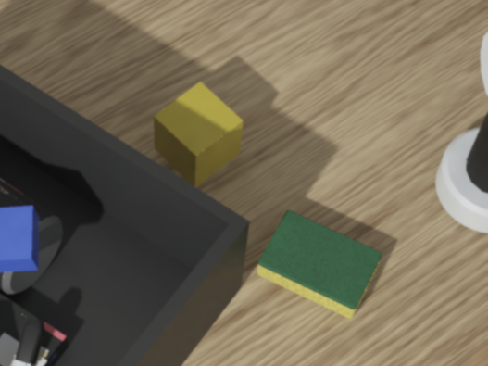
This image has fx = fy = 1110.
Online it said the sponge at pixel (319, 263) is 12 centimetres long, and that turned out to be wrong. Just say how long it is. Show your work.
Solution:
Depth: about 92.5 cm
Endpoints: (270, 240), (366, 286)
Span in pixels = sqrt((366 - 270)^2 + (286 - 240)^2) = 106 px
Physical span = depth * span in pixels / focal length = 92.5 * 106 / 1110 = 8.8 cm
